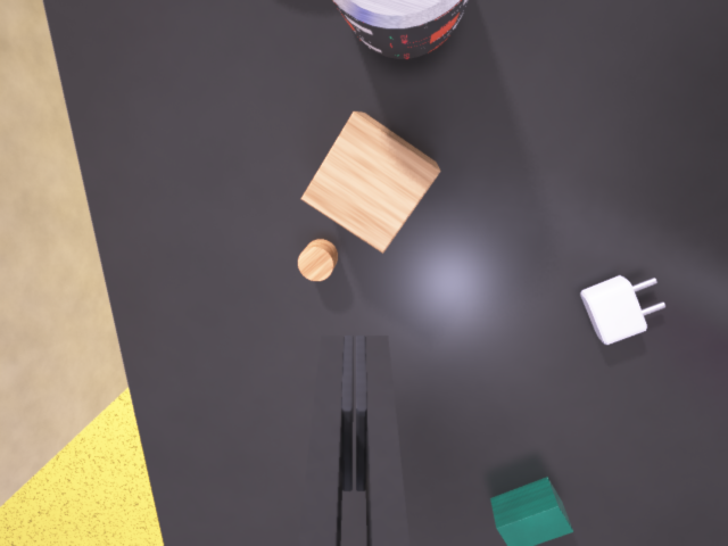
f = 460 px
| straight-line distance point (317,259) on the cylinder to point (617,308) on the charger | 7.9 in |
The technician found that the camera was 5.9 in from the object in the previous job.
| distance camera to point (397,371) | 14.2 in |
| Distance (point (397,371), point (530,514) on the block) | 5.8 in |
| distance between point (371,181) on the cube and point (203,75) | 5.6 in |
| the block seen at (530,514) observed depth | 13.9 in |
